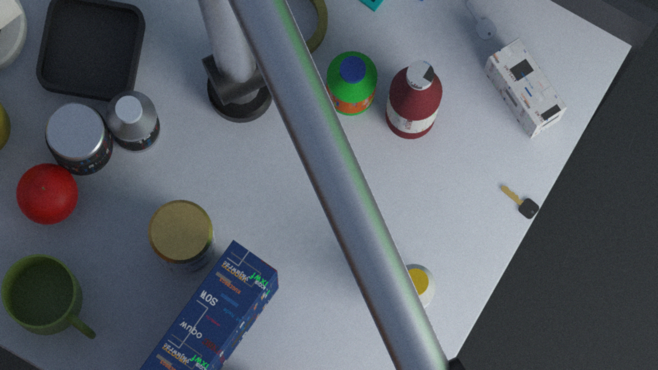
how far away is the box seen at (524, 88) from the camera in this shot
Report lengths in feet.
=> 8.5 ft
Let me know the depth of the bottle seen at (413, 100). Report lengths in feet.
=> 8.2 ft
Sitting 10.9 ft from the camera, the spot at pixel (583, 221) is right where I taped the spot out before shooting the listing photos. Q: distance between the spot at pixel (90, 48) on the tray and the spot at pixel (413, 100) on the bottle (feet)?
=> 1.4 ft
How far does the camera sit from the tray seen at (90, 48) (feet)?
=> 8.8 ft
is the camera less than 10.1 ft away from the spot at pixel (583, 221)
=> no
